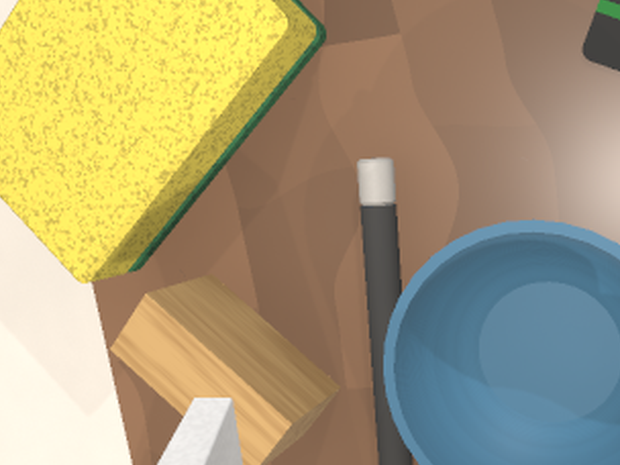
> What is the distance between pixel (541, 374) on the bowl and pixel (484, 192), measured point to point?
5.4 centimeters
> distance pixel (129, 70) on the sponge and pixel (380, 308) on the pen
9.5 centimeters
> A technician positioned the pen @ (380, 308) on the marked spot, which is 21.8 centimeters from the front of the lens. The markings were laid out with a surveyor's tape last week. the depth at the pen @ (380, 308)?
21.8 centimeters
